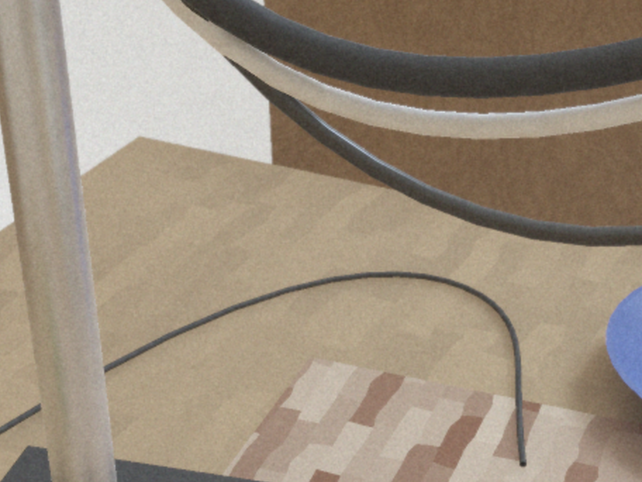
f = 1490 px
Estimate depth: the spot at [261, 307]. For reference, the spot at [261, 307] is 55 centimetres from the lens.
It's 55 centimetres away.

